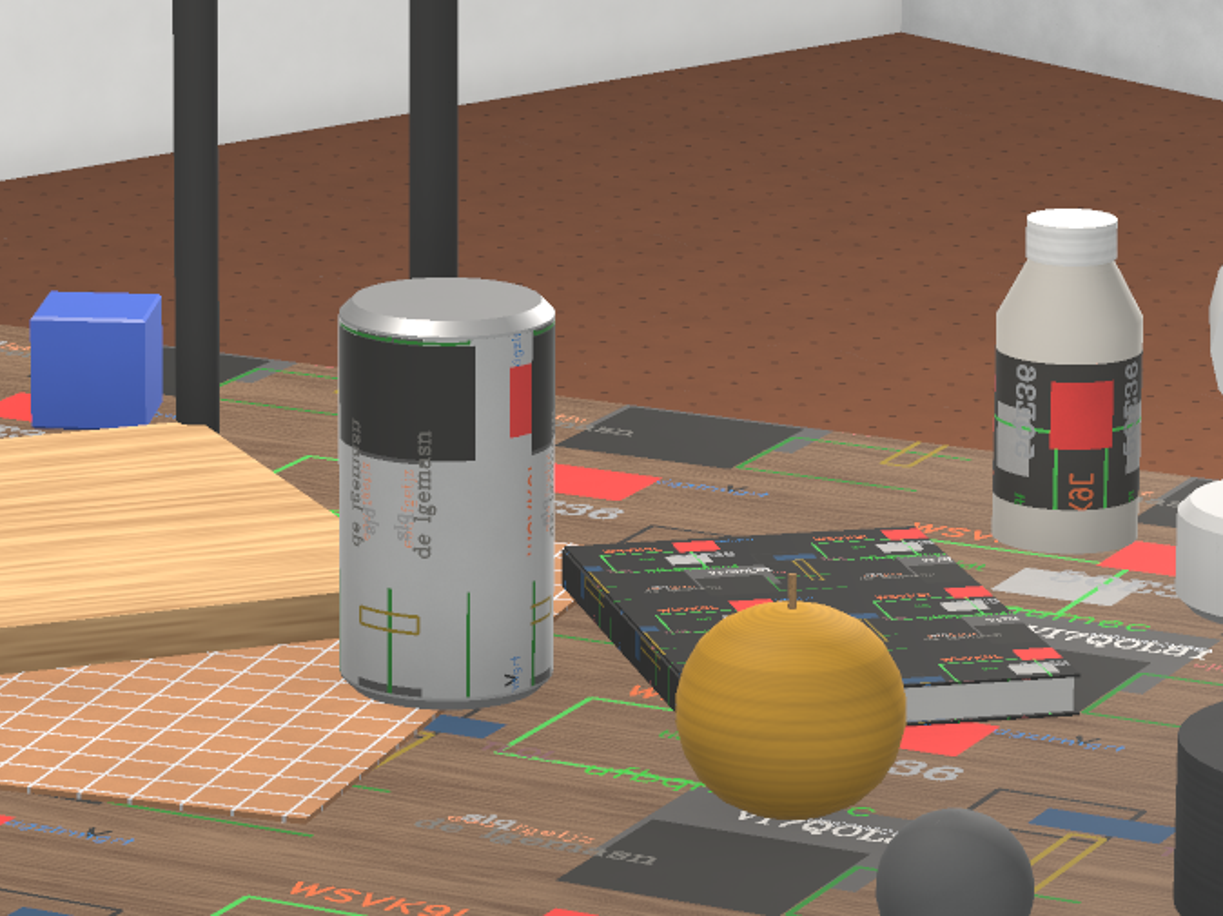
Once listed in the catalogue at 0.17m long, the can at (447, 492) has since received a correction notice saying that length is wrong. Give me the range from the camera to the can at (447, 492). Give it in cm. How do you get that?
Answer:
True size ≈ 13.2 cm
Endpoints: (447, 278), (447, 708)
Size in the image = 708 - 278 = 430 px
Focal length ≈ 6570 px
Distance = focal length * true size / size in the image = 6570 * 13.2 / 430 = 201.7 cm
